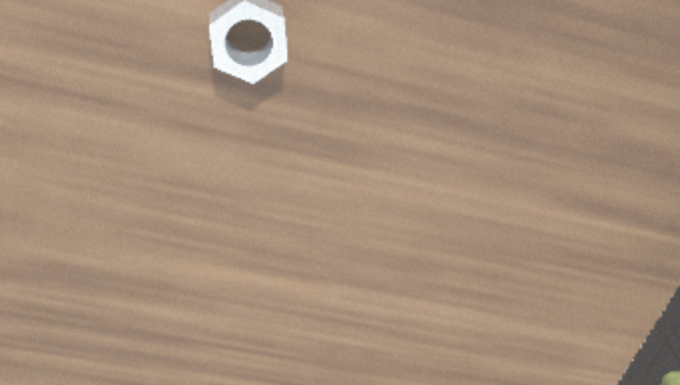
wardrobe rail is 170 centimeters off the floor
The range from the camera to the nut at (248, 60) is 24 centimeters.
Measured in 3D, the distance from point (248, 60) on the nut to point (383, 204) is 6 centimeters.
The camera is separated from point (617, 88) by 26 centimeters.
